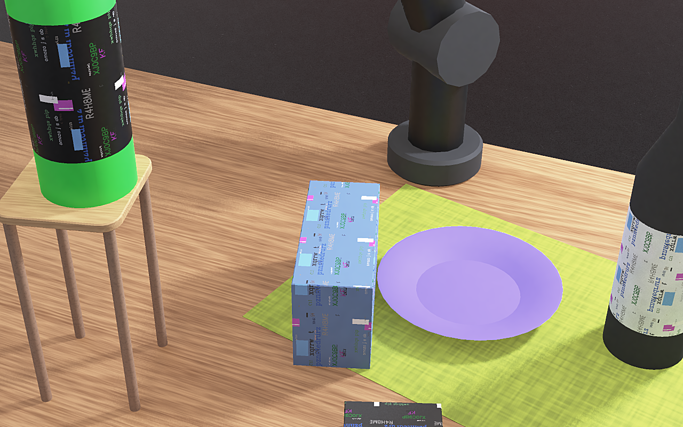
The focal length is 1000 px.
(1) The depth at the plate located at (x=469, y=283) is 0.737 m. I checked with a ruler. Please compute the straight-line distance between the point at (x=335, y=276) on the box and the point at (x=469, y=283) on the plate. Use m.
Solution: 0.142
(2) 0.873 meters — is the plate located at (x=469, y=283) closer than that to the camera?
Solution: Yes.
